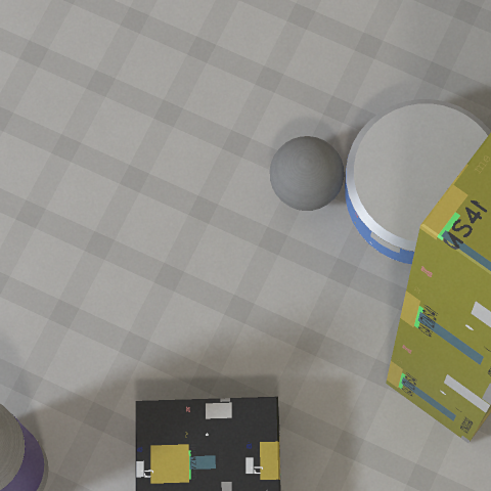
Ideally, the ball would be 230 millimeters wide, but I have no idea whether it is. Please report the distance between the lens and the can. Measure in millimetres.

About 877 millimeters

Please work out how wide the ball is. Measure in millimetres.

About 38 millimeters

